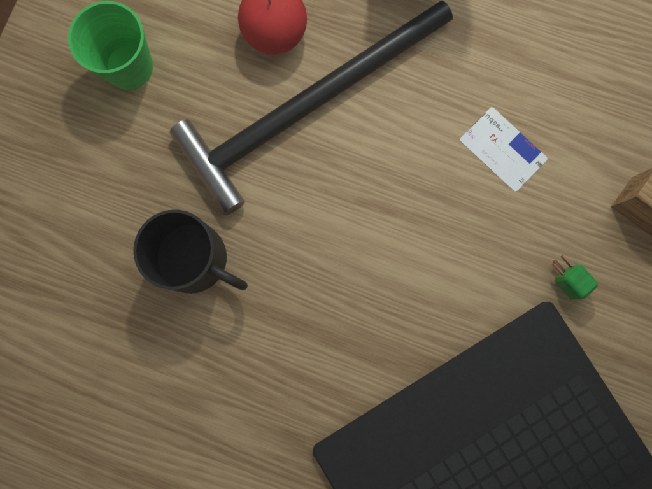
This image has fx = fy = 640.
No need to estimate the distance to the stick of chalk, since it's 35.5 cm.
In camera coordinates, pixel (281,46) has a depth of 68.9 cm.
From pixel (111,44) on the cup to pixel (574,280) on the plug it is 56.3 cm.
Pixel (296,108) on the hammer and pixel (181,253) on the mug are 20.1 cm apart.
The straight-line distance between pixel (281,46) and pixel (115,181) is 23.5 cm.
